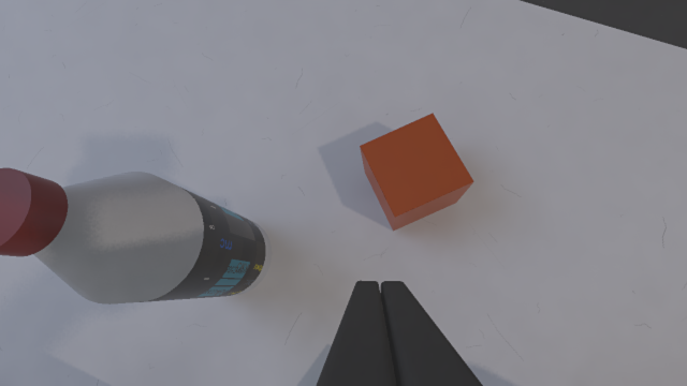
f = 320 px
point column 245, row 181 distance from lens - 302 millimetres.
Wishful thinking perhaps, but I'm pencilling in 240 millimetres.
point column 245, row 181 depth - 302 millimetres.
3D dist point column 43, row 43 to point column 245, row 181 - 336 millimetres.
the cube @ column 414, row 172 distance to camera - 222 millimetres.
